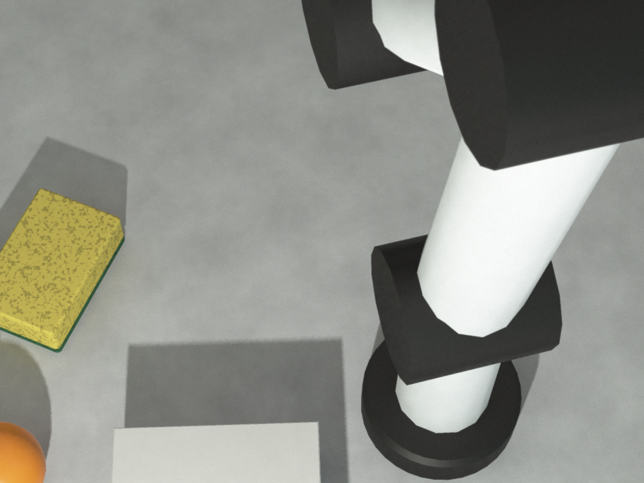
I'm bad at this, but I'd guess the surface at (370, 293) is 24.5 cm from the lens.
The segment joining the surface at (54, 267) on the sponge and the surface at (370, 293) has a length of 24.7 cm.
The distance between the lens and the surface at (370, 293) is 102.9 cm.
